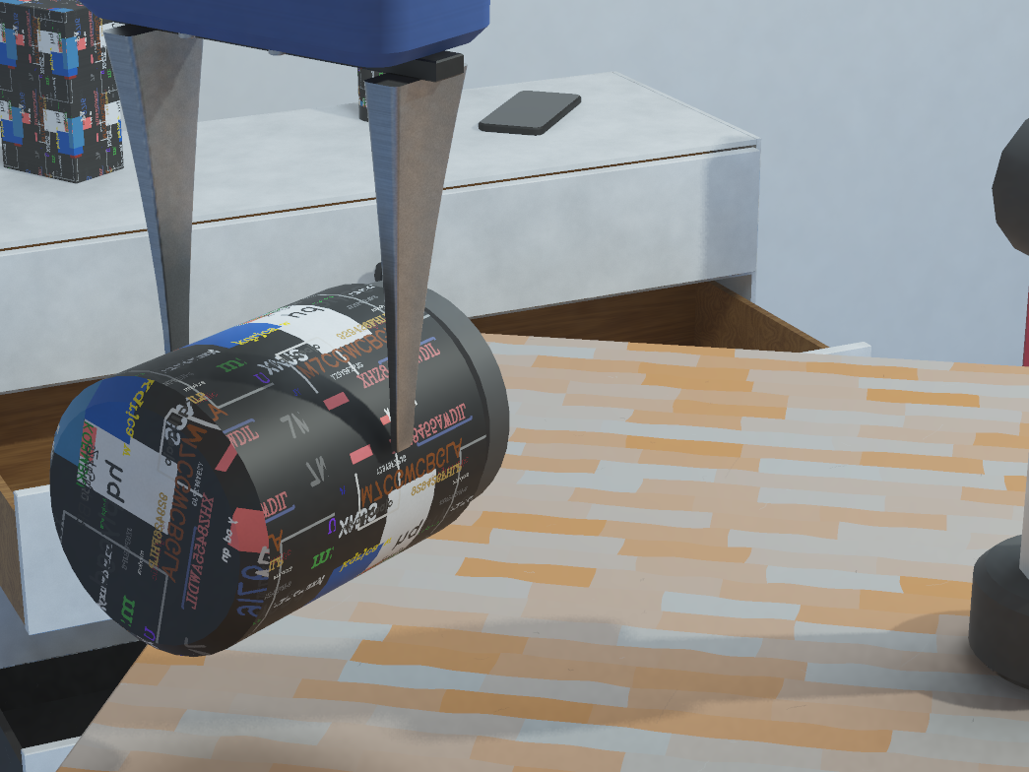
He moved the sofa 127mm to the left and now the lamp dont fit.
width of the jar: 85mm
